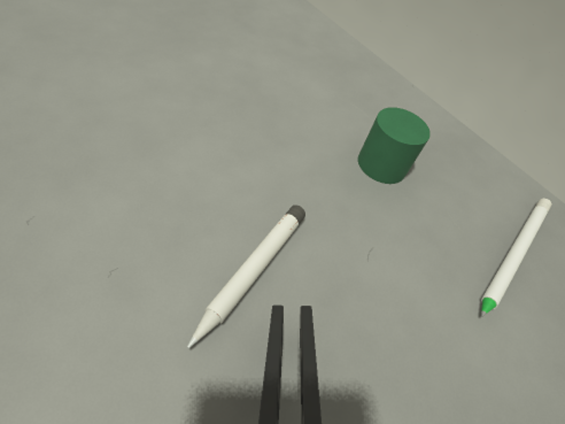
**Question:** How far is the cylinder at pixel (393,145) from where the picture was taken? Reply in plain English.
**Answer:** Looks like 0.222 m.

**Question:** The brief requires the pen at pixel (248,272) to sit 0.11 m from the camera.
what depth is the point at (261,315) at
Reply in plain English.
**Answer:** The depth is 0.177 m.

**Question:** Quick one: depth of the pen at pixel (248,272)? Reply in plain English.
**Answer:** The camera is 0.178 m from the pen at pixel (248,272).

